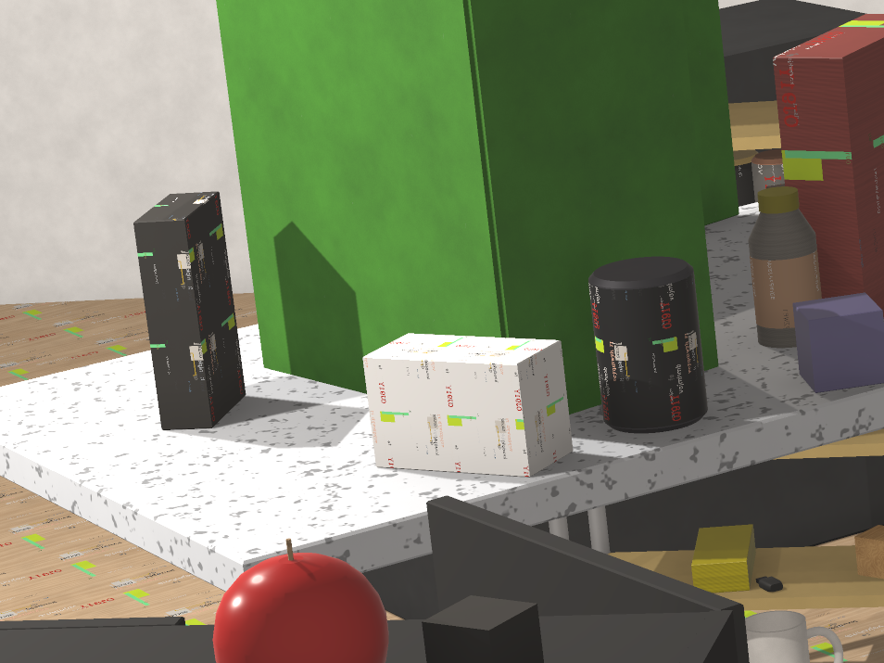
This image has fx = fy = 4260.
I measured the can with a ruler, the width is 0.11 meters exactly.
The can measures 0.11 meters across.
